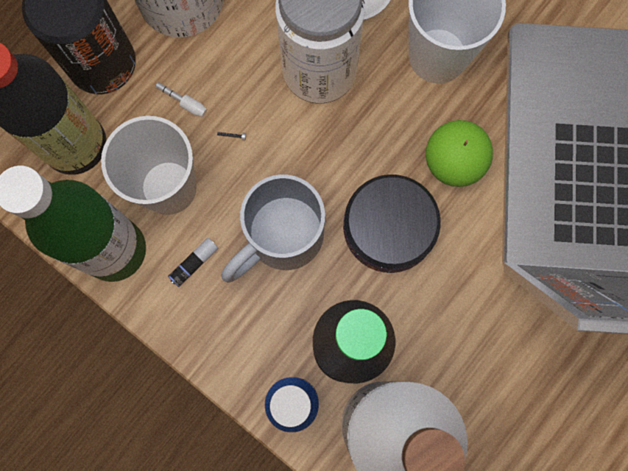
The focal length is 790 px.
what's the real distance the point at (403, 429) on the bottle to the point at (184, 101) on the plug 41 cm
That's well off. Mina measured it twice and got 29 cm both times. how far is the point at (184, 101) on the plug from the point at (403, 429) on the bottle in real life 29 cm
